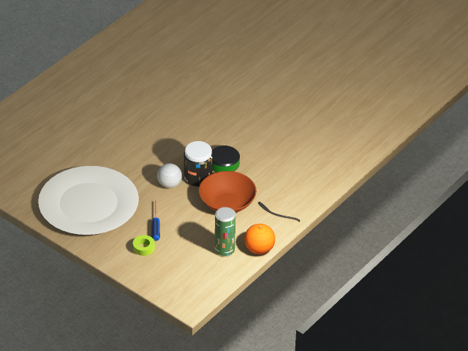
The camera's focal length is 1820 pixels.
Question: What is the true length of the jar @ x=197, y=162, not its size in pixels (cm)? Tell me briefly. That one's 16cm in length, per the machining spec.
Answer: The span of the jar @ x=197, y=162 along its longest direction is 16cm.

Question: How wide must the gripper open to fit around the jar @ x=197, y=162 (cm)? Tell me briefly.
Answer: The jar @ x=197, y=162 has a width of 10cm.

